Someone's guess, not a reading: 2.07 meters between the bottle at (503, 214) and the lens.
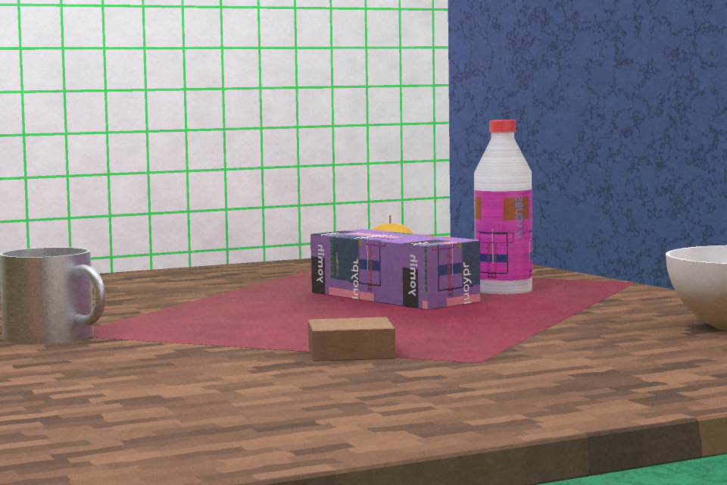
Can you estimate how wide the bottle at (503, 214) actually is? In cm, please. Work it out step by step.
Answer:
Distance ≈ 167.7 cm
Opposite edges: (474, 206), (531, 206)
Size in the image = 531 − 474 = 57 px
Focal length ≈ 1470 px
Real size = distance × size in the image ÷ focal length = 167.7 × 57 ÷ 1470 = 6.5 cm
